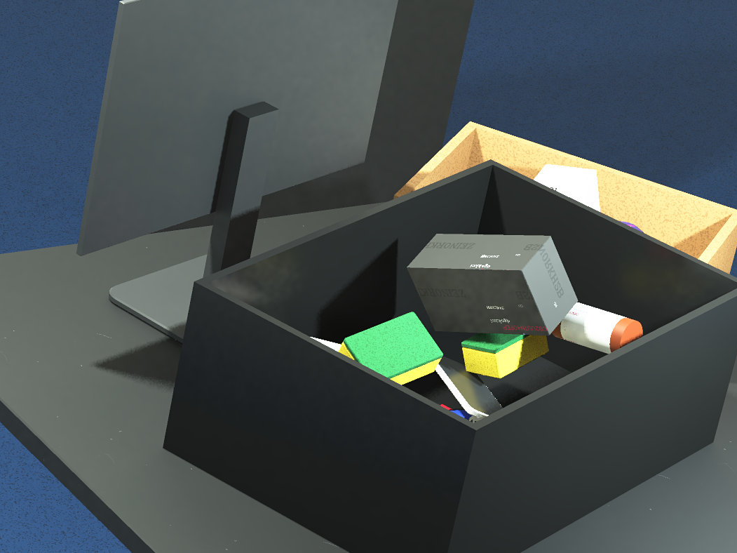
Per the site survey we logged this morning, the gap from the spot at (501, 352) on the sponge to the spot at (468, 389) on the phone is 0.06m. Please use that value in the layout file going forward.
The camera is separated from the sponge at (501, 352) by 3.97m.
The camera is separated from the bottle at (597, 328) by 3.94m.
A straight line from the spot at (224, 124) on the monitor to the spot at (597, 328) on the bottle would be 0.49m long.
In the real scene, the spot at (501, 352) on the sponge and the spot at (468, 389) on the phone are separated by 0.06m, point to point.
